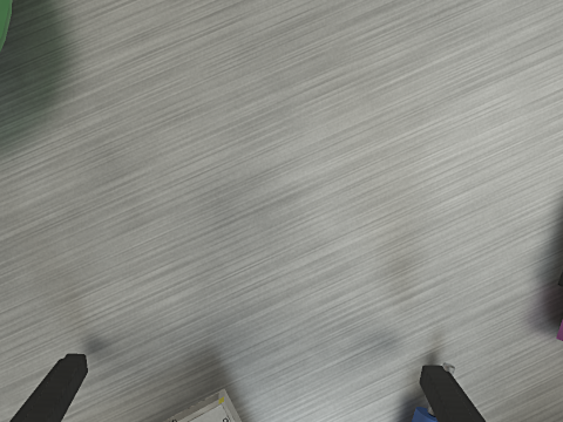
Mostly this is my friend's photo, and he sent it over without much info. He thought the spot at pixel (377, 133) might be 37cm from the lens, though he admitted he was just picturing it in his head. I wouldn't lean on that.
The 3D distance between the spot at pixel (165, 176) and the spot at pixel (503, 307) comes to 13cm.
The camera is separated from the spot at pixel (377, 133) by 15cm.
